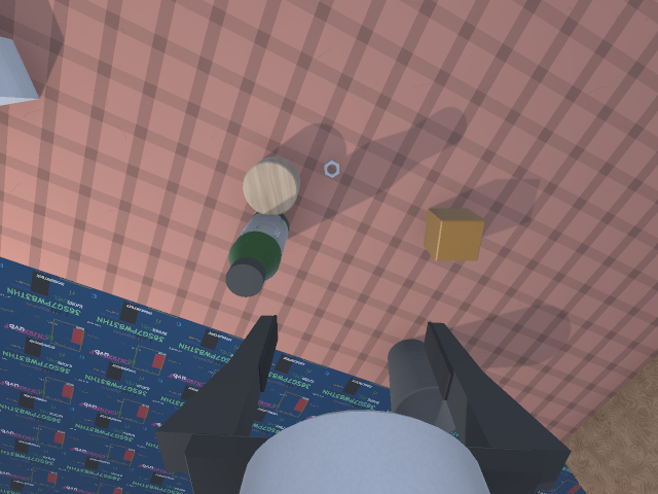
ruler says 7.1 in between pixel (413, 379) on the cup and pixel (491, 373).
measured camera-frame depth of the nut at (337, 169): 13.3 in.
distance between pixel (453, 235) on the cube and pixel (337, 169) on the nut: 5.6 in.
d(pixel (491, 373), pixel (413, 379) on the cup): 7.1 in.
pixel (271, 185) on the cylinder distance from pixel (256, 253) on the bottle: 3.2 in.
